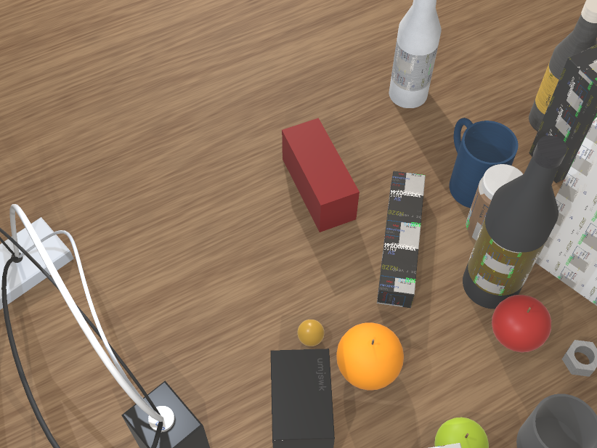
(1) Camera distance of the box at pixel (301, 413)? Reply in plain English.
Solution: The distance from the camera to the box at pixel (301, 413) is 0.832 m.
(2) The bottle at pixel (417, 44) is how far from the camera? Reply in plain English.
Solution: In camera coordinates, the bottle at pixel (417, 44) has a depth of 1.131 m.
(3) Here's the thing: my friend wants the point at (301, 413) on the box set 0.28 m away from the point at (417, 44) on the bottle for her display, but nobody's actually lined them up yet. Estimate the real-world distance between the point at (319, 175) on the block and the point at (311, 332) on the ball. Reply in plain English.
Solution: Measured point to point, the point at (319, 175) on the block and the point at (311, 332) on the ball are 0.22 m apart.
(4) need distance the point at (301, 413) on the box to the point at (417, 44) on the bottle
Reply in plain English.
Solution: Measured in 3D, the distance from the point at (301, 413) on the box to the point at (417, 44) on the bottle is 0.562 m.
